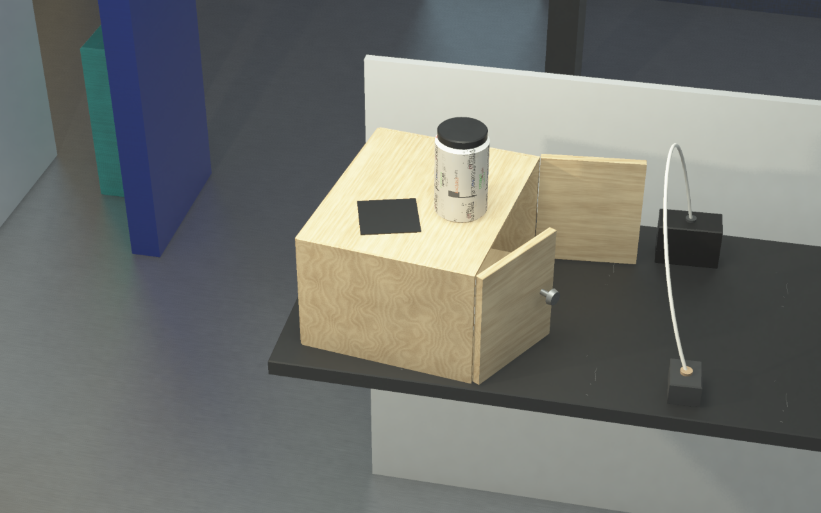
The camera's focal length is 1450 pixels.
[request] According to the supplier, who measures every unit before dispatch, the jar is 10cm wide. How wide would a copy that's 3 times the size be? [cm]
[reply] 30cm
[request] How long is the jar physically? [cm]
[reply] 20cm
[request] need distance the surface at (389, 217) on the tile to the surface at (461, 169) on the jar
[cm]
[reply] 18cm
